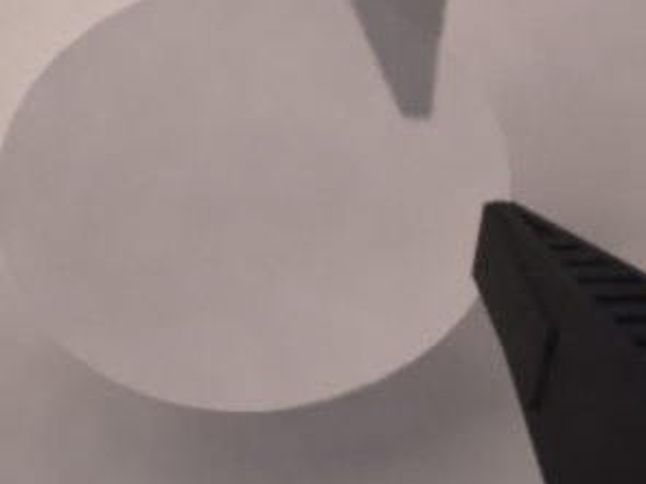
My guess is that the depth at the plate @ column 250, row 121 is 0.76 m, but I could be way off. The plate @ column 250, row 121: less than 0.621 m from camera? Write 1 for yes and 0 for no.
1
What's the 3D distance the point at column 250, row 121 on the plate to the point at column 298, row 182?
0.014 m
